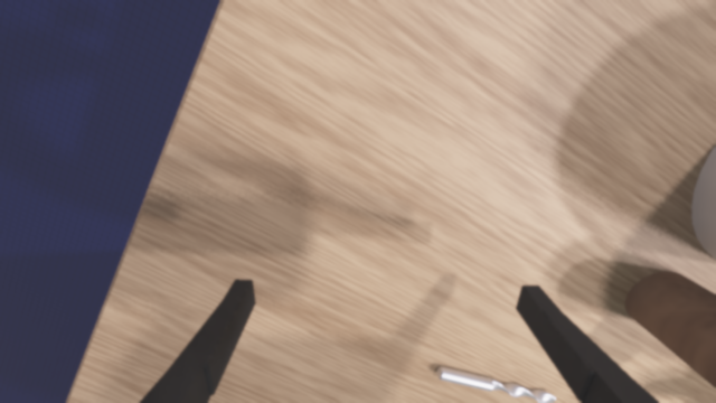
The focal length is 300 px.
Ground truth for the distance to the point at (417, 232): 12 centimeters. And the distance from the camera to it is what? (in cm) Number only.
12
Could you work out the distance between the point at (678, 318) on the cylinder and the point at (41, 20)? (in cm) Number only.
106.1
